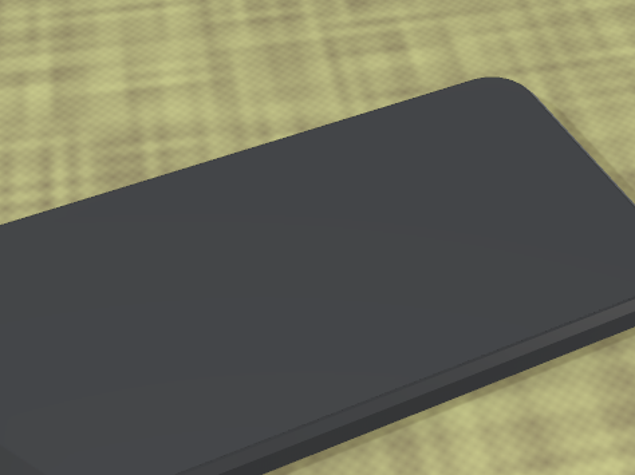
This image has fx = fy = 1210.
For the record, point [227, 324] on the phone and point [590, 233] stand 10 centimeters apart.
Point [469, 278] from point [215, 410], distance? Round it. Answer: 7 centimeters.
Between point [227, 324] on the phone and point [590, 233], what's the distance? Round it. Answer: 10 centimeters.
